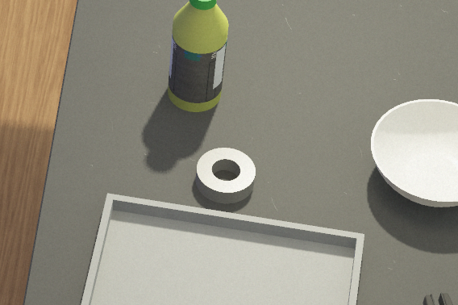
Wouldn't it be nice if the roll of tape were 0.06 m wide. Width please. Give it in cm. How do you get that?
Depth ≈ 205.0 cm
Opposite edges: (196, 175), (255, 175)
Apparent size = 255 - 196 = 59 px
Focal length ≈ 1850 px
Actual size = depth × apparent size / focal length = 205.0 × 59 / 1850 = 6.5 cm
